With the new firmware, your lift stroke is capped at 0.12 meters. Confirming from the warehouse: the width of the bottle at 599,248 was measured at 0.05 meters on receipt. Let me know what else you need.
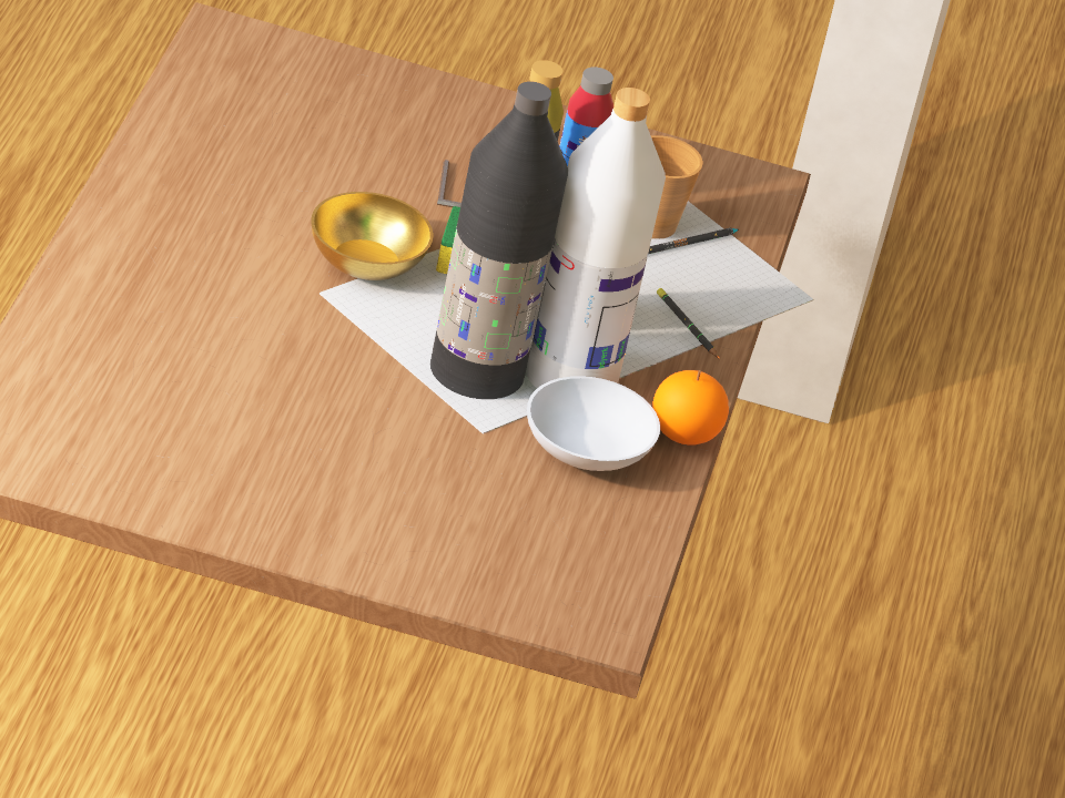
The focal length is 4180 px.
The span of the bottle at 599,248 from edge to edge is 0.05 meters.
